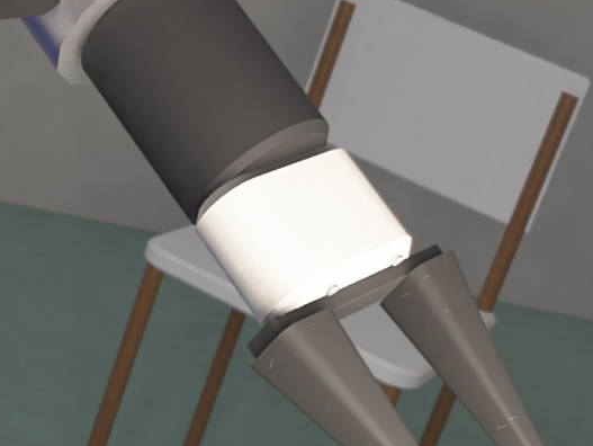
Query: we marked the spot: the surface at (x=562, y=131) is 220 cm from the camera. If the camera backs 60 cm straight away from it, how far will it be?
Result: 280 cm
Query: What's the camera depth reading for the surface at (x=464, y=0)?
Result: approximately 356.7 cm
